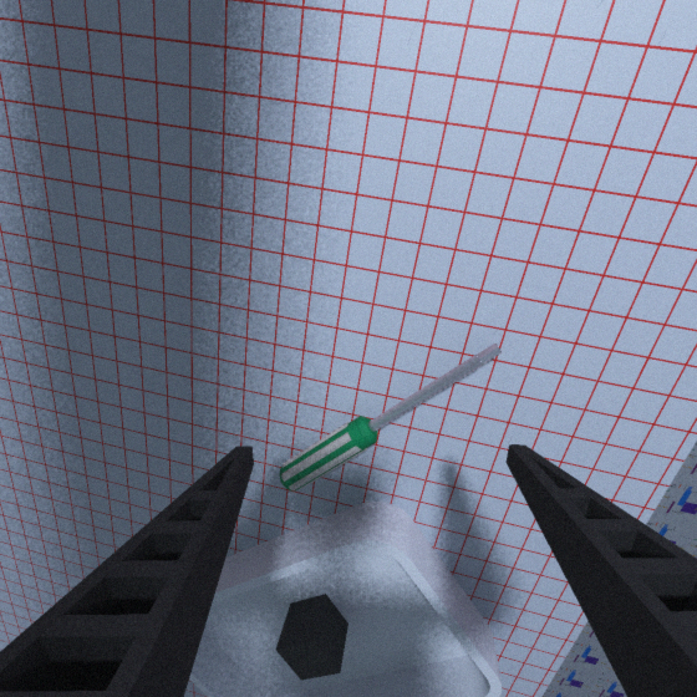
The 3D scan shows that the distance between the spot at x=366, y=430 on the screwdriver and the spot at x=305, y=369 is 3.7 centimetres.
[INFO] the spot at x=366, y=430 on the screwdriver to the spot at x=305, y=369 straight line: 3.7 centimetres
